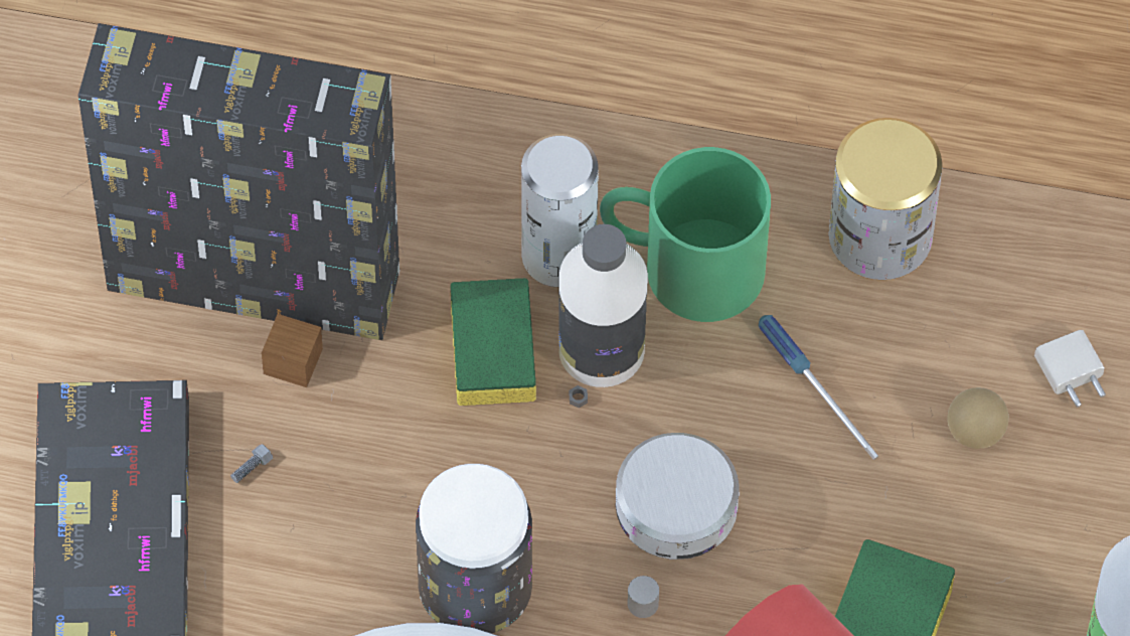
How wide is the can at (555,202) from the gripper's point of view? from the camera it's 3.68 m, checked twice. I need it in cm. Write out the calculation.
Depth = 368.0 cm (as stated)
Opposite edges: (521, 210), (597, 210)
Size in pixels = 597 - 521 = 76 px
Focal length ~ 5300 px
Real size = depth * size in pixels / focal length = 368.0 * 76 / 5300 = 5.3 cm
